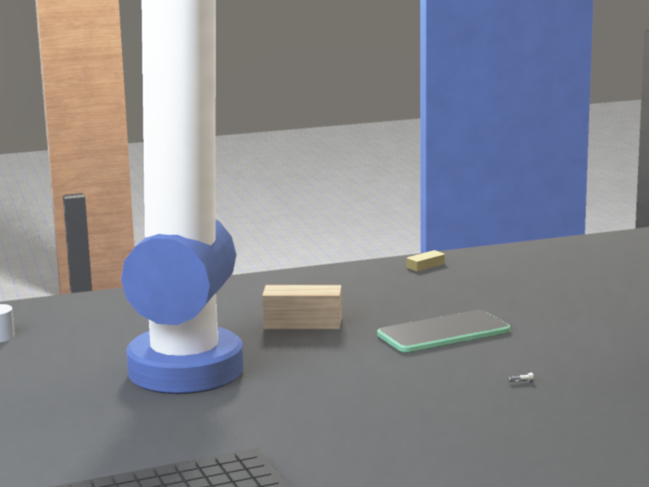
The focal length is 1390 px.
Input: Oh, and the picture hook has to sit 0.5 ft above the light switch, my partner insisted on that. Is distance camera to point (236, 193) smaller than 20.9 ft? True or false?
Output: True.
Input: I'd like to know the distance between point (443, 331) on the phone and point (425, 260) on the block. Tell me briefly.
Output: My estimate is 0.8 ft.
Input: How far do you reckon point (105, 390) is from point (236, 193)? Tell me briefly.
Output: Around 12.3 ft, point to point.
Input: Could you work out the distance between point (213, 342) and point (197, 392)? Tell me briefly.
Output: 0.2 ft or so.
